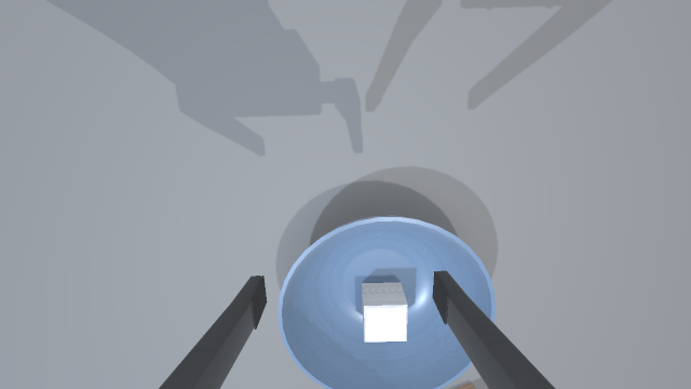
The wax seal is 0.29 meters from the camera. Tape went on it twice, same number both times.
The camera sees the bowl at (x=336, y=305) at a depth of 0.28 meters.
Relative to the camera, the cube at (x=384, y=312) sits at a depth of 0.24 meters.
